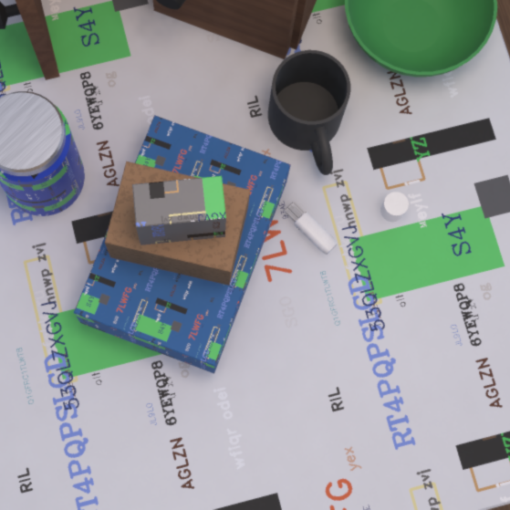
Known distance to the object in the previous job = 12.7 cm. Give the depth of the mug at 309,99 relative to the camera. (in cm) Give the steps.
Actual size ≈ 9.5 cm
Endpoints: (296, 148), (319, 51)
Size in the image = √((319 − 296)² + (148 − 51)²) = 100 px
Focal length ≈ 1200 px
Depth = focal length × actual size ÷ size in the image = 1200 × 9.5 ÷ 100 = 114.0 cm
